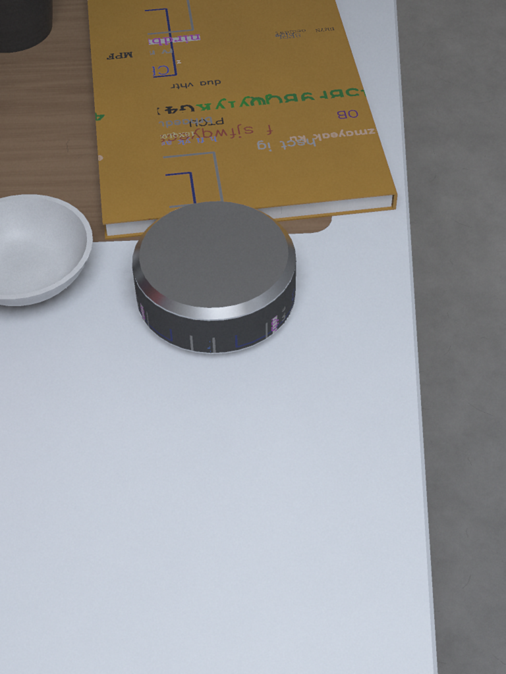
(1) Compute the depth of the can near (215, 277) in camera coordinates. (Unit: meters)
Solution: 0.564 metres
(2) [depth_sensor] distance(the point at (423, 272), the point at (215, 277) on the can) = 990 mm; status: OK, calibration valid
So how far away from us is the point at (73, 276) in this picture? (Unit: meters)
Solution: 0.583 metres
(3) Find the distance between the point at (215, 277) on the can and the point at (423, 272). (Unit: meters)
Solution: 0.99 metres
